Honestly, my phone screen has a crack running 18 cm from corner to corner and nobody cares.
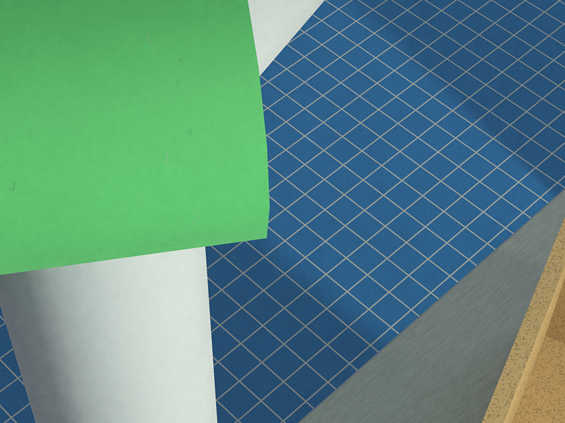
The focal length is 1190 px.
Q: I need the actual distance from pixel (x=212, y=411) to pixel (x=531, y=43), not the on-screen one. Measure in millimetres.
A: 1662 mm
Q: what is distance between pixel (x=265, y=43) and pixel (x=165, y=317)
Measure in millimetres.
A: 102 mm
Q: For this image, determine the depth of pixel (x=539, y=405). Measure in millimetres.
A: 825 mm
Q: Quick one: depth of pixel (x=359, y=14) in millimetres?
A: 2062 mm
